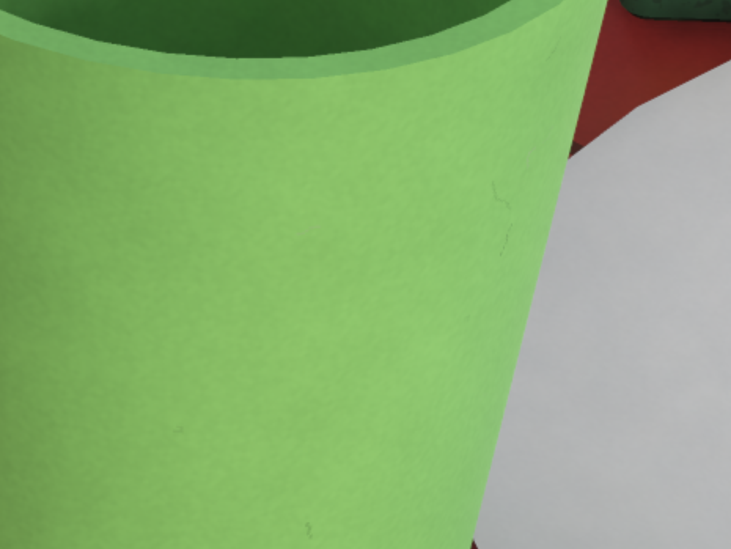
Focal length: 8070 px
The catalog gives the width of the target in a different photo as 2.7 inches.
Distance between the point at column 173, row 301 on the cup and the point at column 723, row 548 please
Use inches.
4.3 inches
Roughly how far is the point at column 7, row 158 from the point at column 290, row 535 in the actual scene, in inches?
1.8 inches
